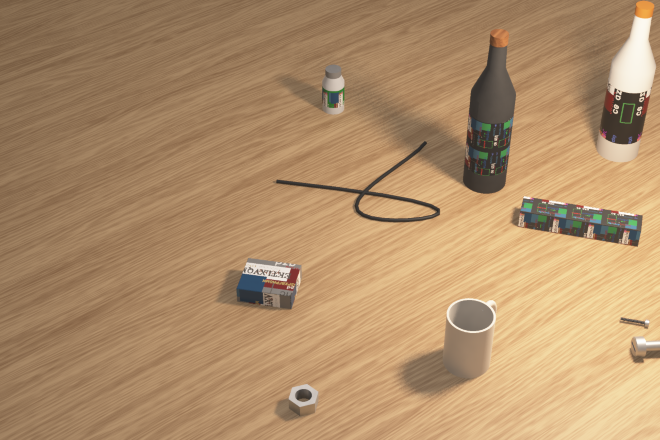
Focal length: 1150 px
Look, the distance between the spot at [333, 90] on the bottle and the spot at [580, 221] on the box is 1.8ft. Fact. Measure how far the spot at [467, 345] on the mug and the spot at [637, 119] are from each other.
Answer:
Approximately 2.1ft.
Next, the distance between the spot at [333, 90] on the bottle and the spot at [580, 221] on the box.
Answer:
1.8ft.
